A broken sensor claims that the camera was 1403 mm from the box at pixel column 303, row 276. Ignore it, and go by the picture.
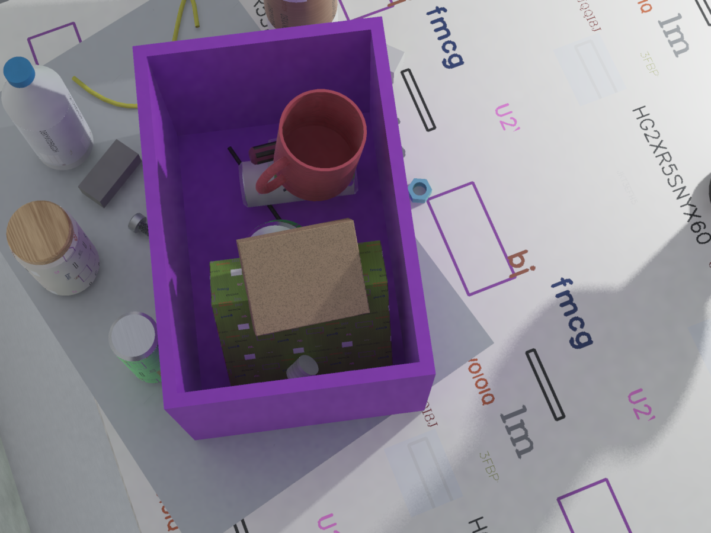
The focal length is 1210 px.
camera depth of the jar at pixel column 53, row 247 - 1276 mm
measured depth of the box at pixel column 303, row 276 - 1195 mm
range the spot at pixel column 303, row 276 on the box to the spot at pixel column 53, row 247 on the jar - 280 mm
